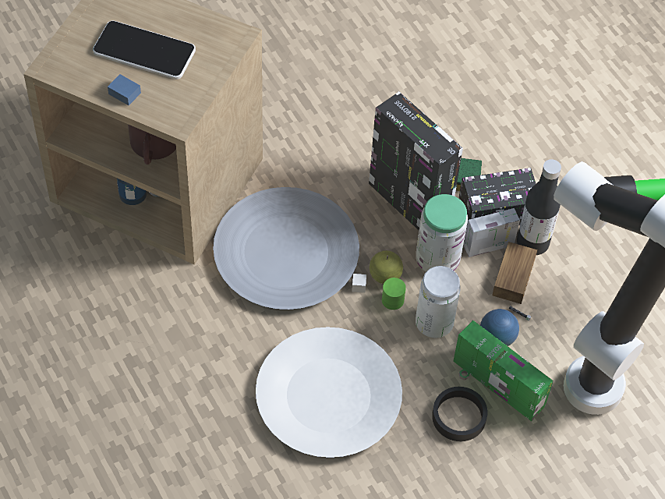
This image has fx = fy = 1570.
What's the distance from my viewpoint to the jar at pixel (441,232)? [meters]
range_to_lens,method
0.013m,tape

Roughly 2.69m. The 0.013m figure must have the wrong number or unit.

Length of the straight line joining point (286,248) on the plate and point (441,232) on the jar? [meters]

about 0.3m

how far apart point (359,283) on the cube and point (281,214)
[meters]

about 0.21m

